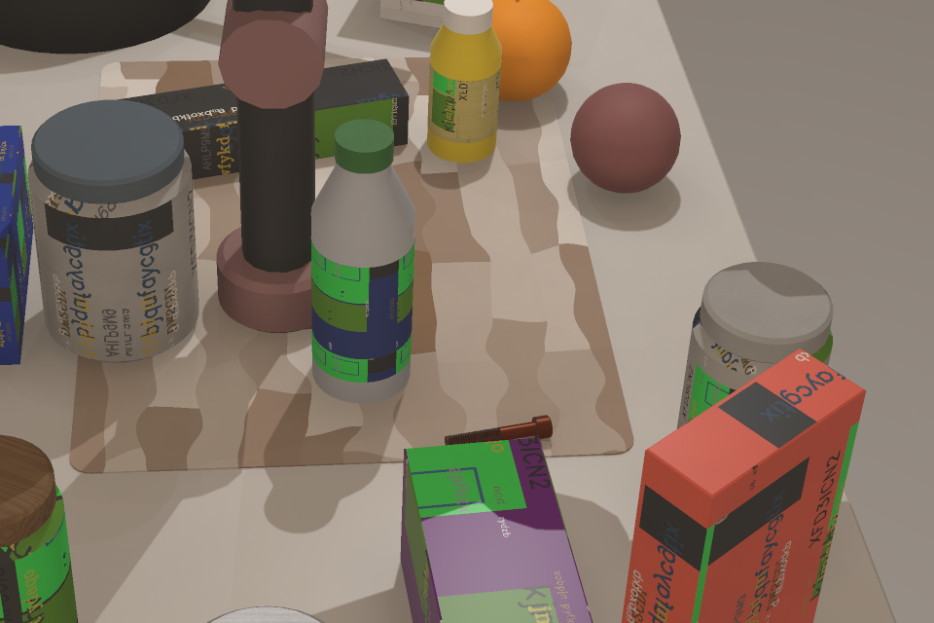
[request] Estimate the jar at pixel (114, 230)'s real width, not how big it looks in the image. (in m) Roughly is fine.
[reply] approx. 0.08 m
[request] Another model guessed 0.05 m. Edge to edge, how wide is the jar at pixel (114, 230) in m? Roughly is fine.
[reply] approx. 0.08 m
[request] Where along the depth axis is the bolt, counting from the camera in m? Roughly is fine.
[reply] approx. 1.04 m
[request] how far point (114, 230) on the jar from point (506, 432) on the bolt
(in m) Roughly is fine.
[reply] approx. 0.23 m
